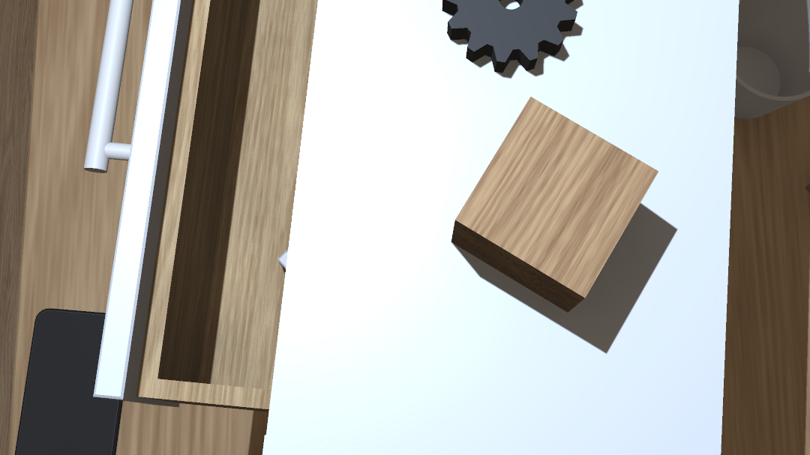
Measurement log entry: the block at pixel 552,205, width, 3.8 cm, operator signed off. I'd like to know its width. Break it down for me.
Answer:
Real size ≈ 3.8 cm (your figure)
There's nothing to calculate: the width is 3.8 cm.
